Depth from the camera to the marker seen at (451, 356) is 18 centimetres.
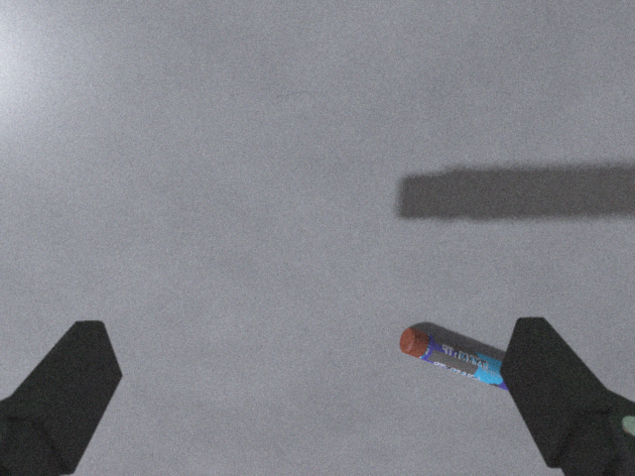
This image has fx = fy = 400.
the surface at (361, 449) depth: 23 centimetres
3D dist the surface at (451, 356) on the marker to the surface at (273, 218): 10 centimetres
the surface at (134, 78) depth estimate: 13 centimetres
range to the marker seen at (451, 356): 18 centimetres
